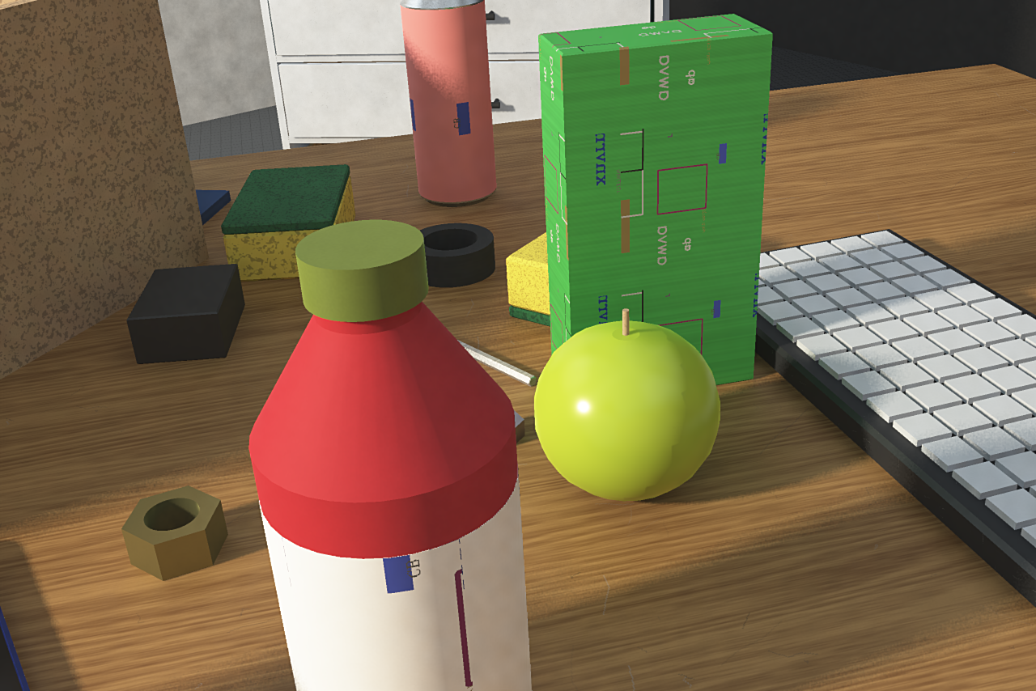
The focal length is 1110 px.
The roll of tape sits 24.3in from the camera.
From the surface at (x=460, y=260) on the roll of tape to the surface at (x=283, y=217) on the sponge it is 4.2in.
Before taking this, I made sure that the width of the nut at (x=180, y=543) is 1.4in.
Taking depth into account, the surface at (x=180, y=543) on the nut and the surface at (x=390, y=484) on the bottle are 7.1in apart.
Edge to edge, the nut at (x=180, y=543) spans 1.4in.
